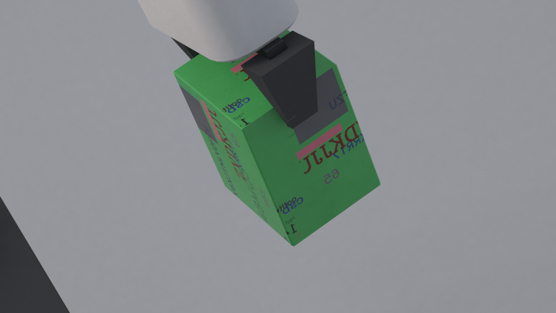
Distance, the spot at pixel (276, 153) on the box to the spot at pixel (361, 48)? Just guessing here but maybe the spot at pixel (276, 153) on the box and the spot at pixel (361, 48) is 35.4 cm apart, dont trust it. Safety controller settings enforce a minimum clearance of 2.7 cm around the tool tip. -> ~218.8 cm
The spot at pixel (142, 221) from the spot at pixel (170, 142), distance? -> ~20.6 cm
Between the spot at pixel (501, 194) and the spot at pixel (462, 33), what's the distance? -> ~45.6 cm
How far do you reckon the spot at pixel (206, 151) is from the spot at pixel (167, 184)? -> ~10.7 cm
